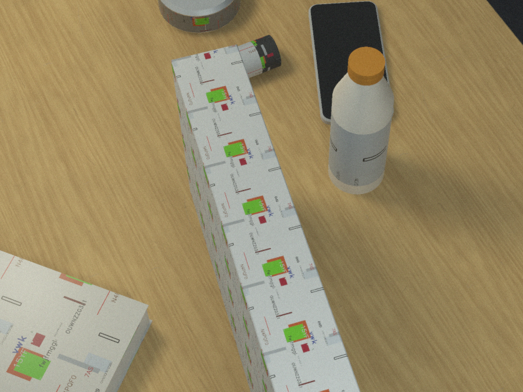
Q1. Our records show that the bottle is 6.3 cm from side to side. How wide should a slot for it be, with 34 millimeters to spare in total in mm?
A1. 97 millimeters

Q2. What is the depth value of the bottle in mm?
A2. 1151 millimeters

